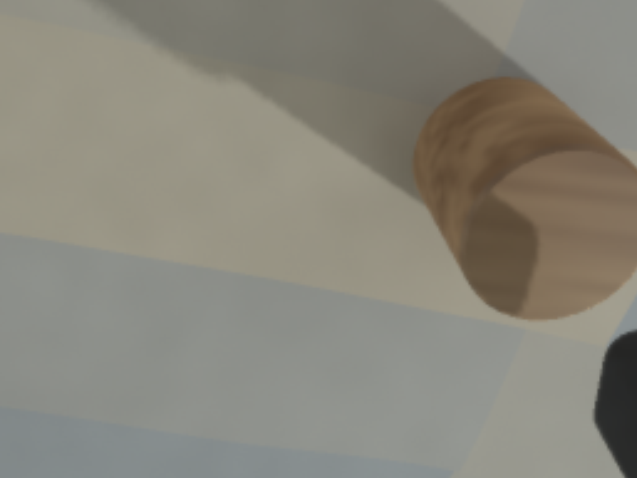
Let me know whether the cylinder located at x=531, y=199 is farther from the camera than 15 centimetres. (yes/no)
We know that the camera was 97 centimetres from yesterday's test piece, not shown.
no

